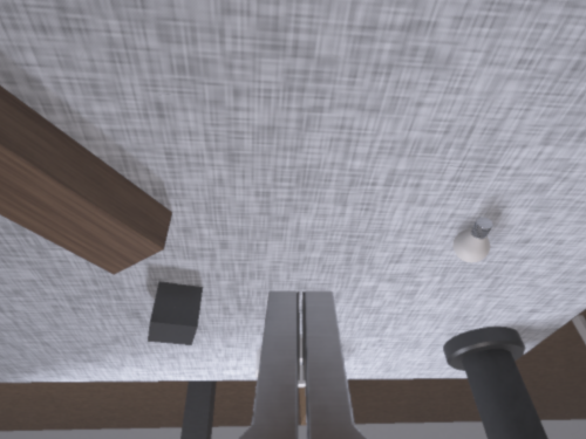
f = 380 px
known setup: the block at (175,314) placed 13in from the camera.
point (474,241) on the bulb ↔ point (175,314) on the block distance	10in
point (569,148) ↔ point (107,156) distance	12in
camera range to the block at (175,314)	13in
